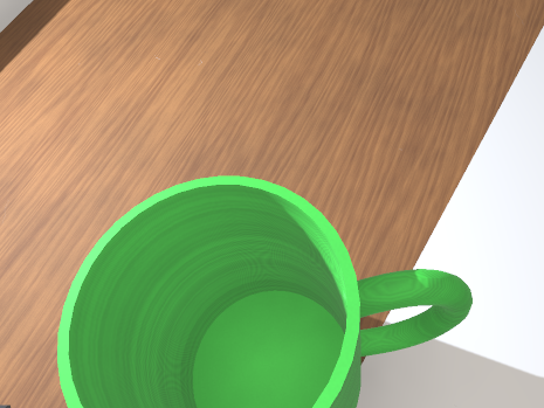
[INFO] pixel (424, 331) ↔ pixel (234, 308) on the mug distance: 0.089 meters
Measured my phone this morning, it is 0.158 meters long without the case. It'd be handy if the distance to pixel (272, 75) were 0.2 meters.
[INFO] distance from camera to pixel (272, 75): 0.289 meters
